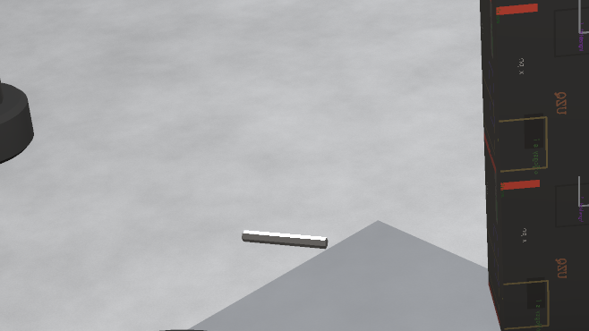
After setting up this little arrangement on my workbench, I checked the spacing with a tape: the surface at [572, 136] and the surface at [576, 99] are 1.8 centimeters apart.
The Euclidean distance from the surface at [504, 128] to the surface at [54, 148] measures 38.4 centimeters.
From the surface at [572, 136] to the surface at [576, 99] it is 1.8 centimeters.
